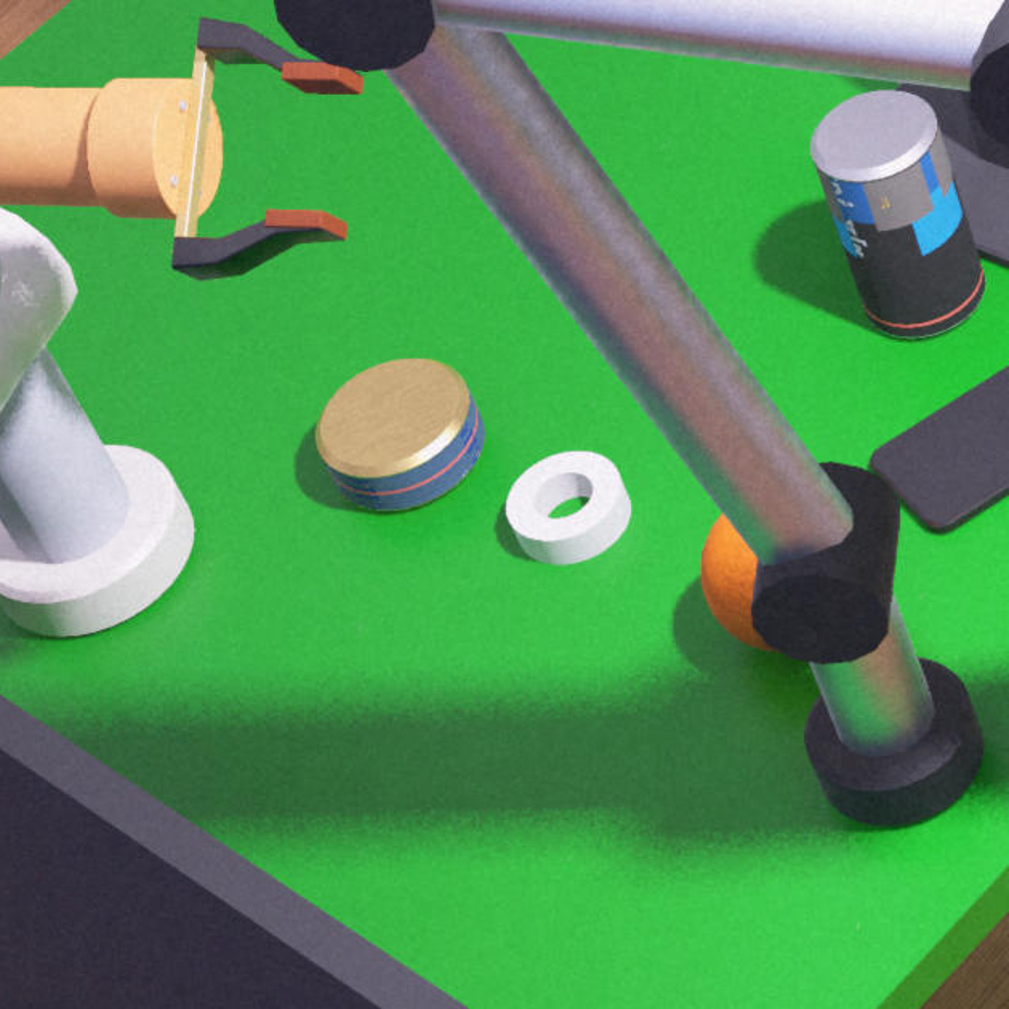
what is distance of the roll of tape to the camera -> Around 1.96 meters.
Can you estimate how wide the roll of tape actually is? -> I'd put it at 0.06 meters.
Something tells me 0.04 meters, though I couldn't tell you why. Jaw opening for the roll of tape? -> 0.06 meters or so.
